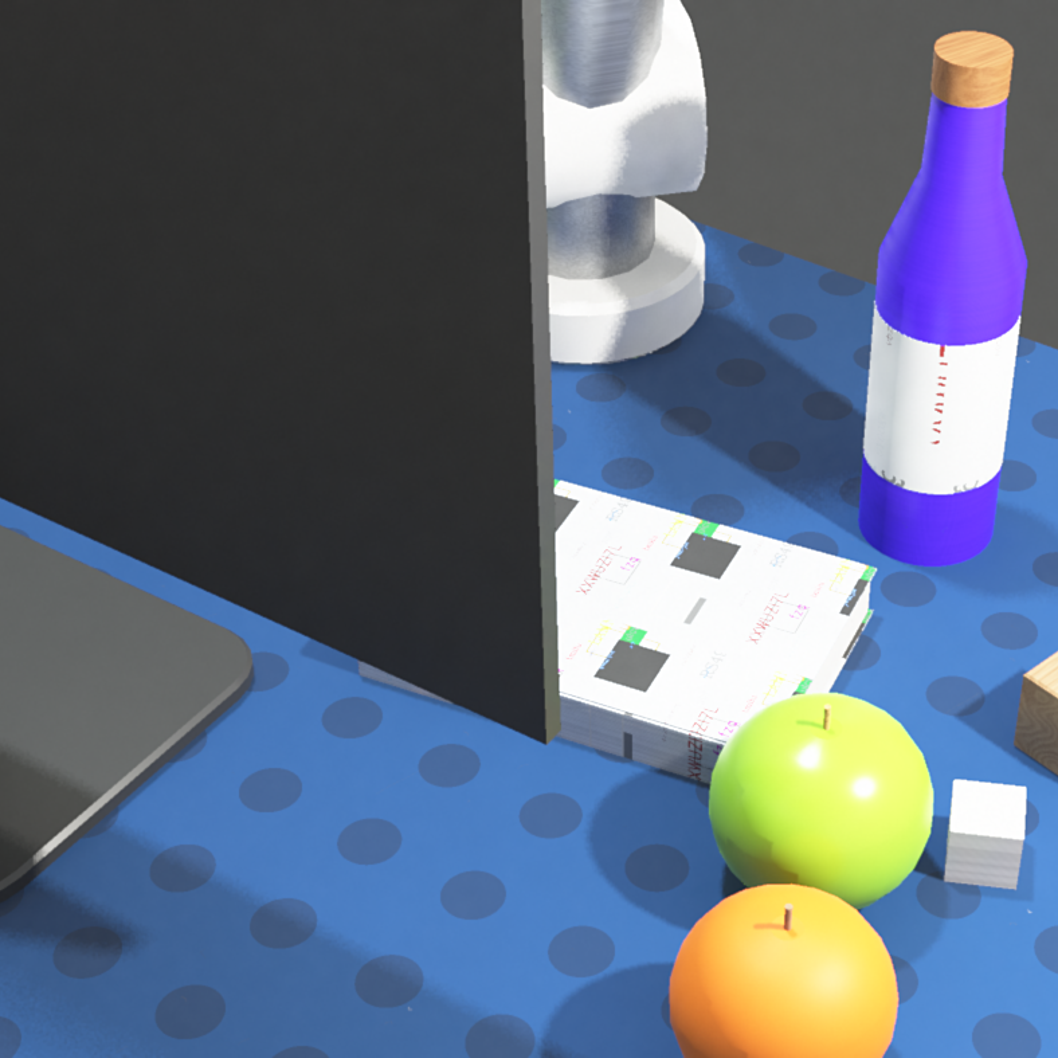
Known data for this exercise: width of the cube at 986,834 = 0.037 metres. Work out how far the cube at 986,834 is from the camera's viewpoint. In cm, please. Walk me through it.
Physical span = 3.7 cm (your figure)
Endpoints: (948, 830), (1023, 838)
Span in pixels = sqrt((1023 - 948)**2 + (838 - 830)**2) = 75 px
Focal length ~ 2290 px
Depth = focal length * physical span / span in pixels = 2290 * 3.7 / 75 = 113.0 cm
